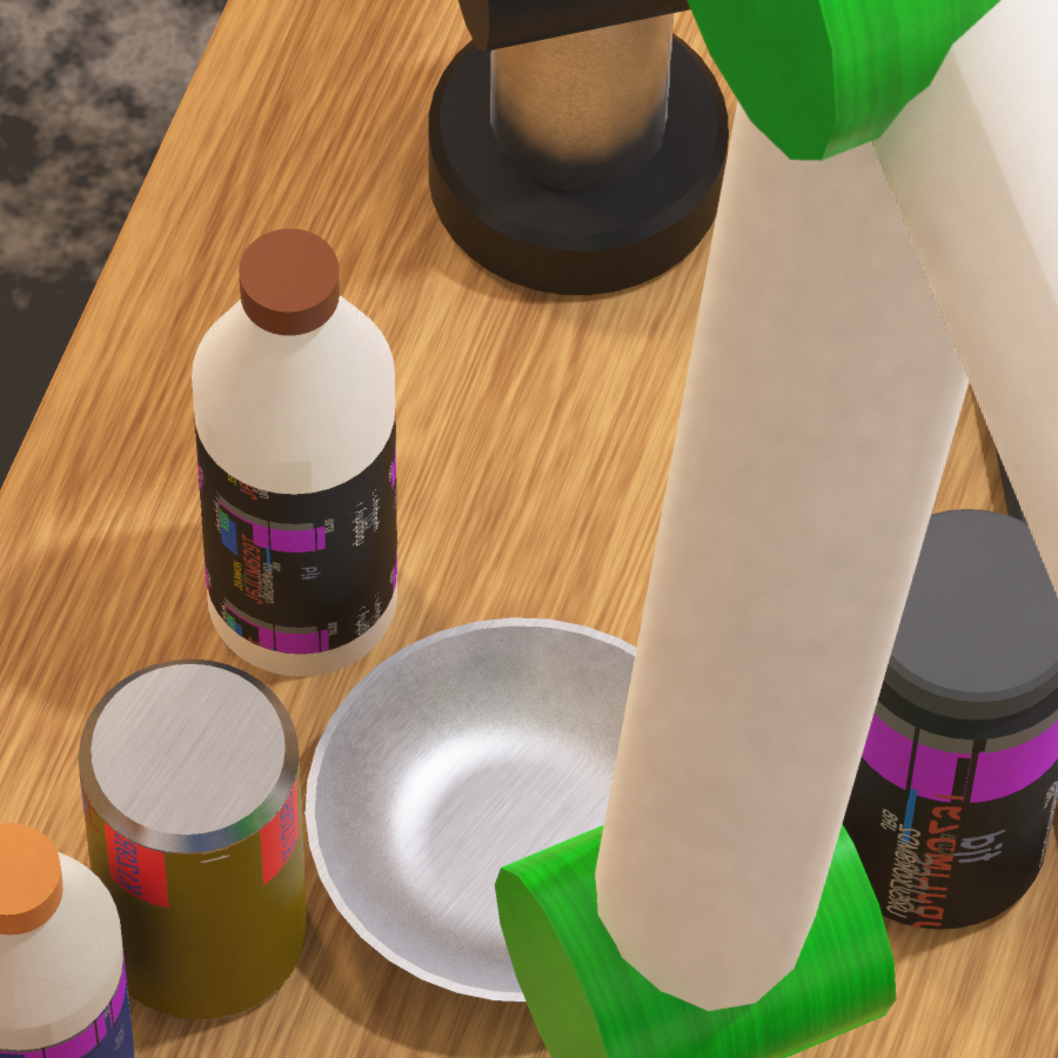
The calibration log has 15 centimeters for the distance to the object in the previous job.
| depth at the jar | 161 centimeters |
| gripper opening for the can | 6 centimeters |
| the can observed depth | 160 centimeters |
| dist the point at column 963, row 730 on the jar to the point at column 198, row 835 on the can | 23 centimeters |
